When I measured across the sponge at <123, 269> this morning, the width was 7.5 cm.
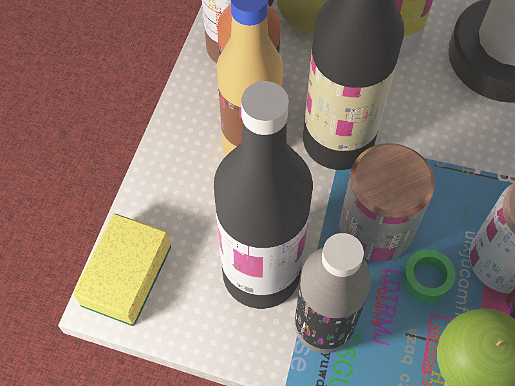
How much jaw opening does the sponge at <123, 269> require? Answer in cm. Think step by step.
Physical size ≈ 7.5 cm (as stated)
No estimate is needed, so the answer is 7.5 cm.
